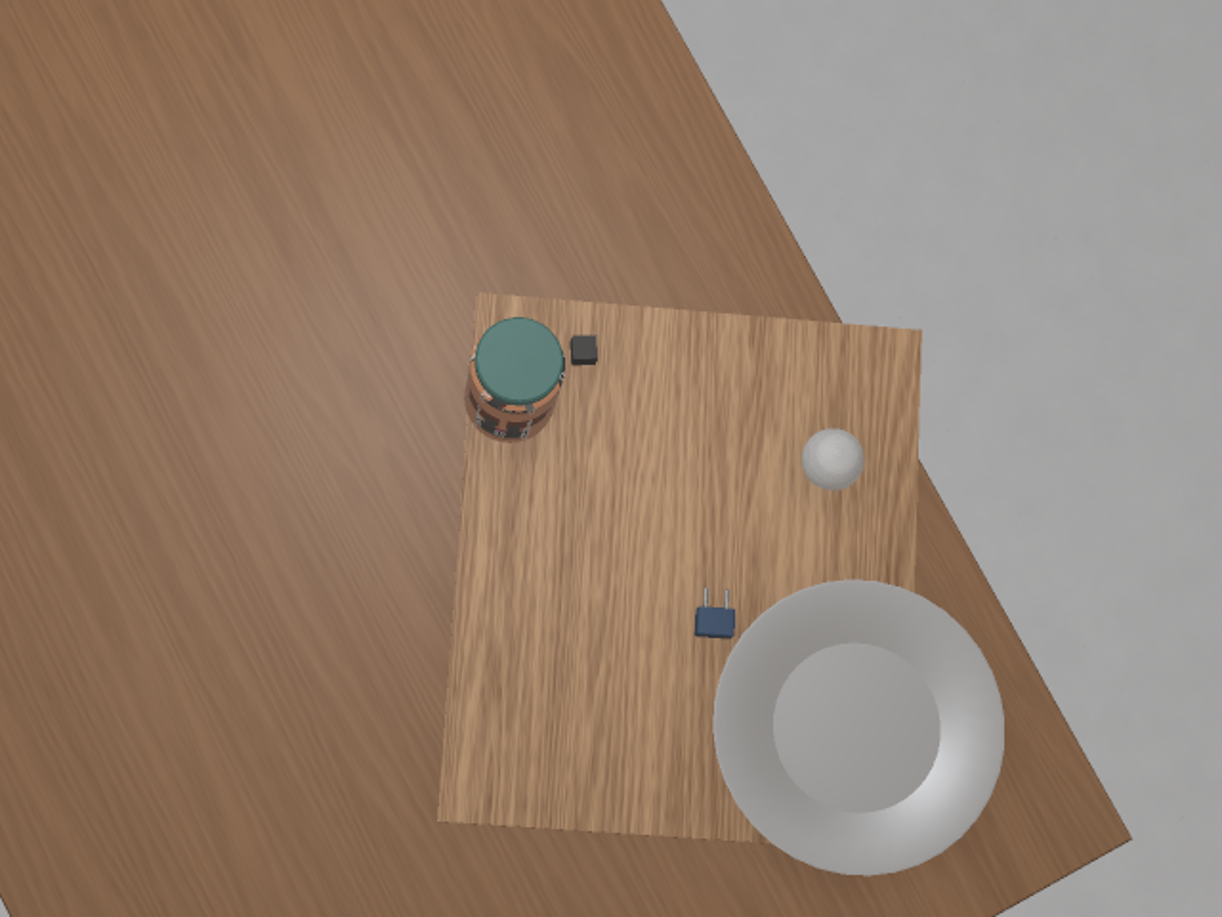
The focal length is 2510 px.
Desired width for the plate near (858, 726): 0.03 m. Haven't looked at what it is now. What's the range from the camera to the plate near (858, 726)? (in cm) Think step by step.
Real size ~ 26.3 cm
Edges: (754, 622), (963, 832)
Apparent size = sqrt((963 - 754)**2 + (832 - 622)**2) = 296 px
Depth = focal length * real size / apparent size = 2510 * 26.3 / 296 = 223.0 cm
